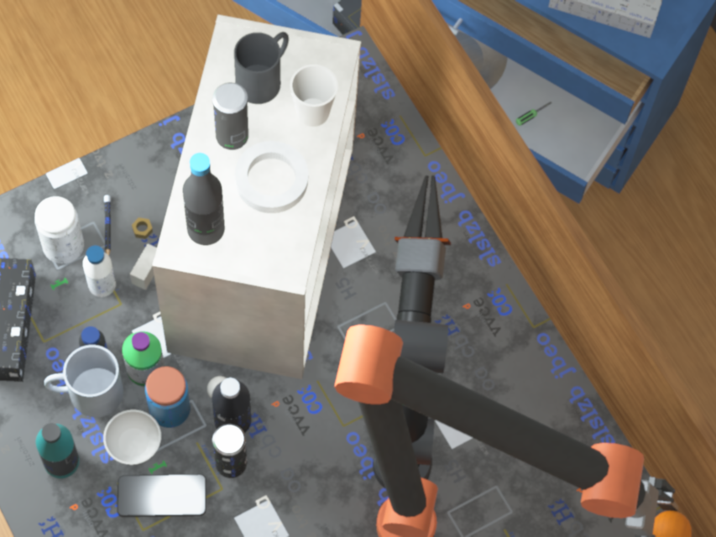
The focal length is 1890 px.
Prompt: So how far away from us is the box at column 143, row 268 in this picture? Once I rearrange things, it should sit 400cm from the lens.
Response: 327cm.

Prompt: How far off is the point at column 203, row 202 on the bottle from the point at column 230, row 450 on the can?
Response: 47cm.

